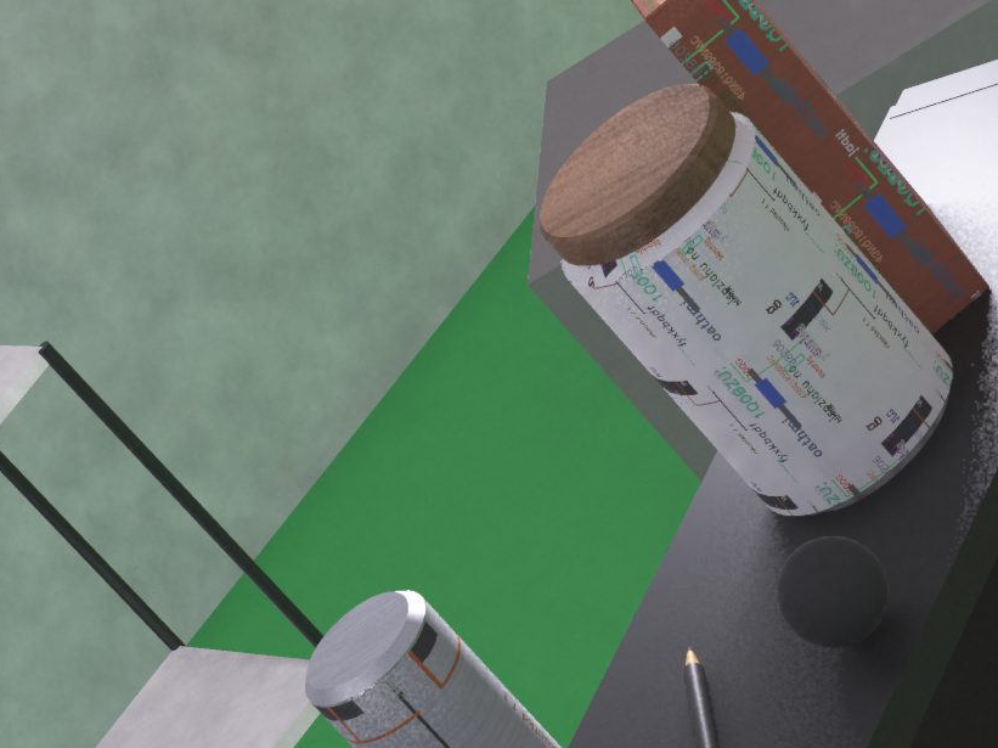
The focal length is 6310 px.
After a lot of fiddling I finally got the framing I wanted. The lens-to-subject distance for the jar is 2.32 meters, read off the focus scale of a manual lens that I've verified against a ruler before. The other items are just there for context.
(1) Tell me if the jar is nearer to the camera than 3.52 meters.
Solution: Yes
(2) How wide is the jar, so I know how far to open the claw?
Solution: 0.09 meters
